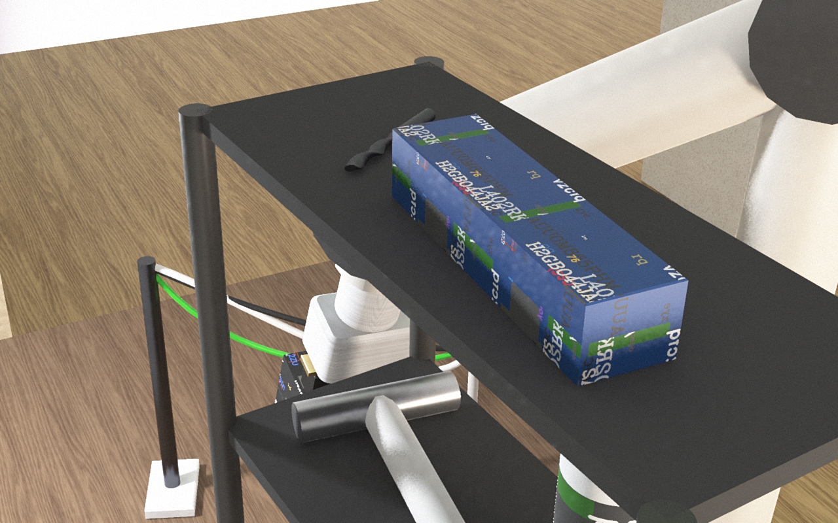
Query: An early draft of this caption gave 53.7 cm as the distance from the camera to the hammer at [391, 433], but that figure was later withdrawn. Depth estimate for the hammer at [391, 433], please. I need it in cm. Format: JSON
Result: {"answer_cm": 73}
